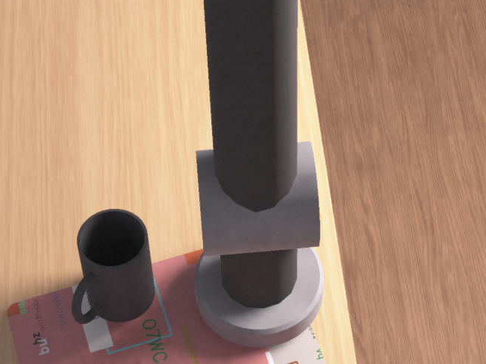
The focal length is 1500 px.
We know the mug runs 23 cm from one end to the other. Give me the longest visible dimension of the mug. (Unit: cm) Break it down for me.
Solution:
Real span = 23.0 cm (your figure)
So the length is 23.0 cm.
